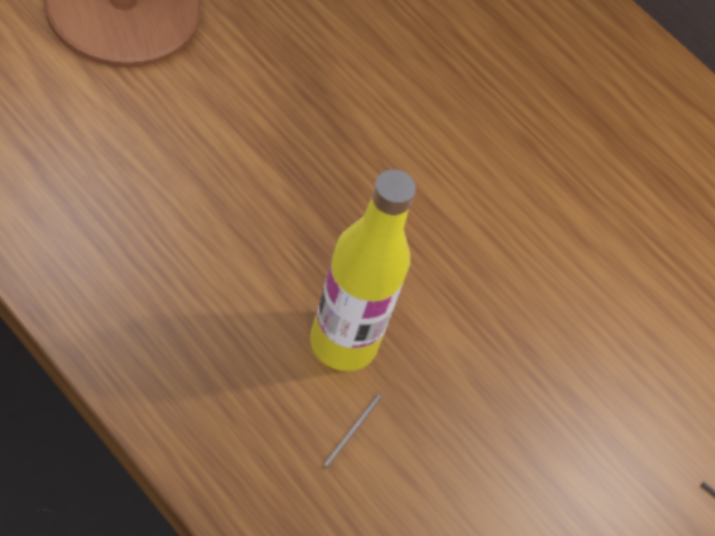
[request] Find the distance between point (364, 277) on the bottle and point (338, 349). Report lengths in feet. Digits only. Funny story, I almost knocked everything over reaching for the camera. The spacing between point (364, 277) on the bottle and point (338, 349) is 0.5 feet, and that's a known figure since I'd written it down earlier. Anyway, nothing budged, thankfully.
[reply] 0.5
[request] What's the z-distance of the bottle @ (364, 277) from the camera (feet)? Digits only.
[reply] 5.4
